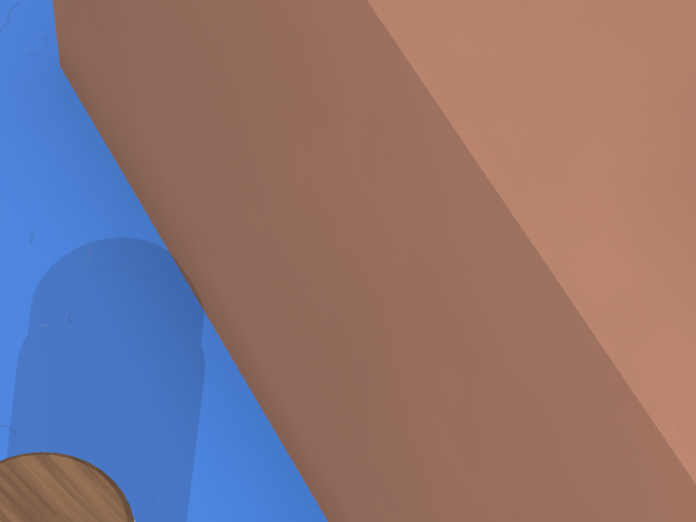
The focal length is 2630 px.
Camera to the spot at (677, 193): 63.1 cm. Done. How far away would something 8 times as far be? 504.8 cm
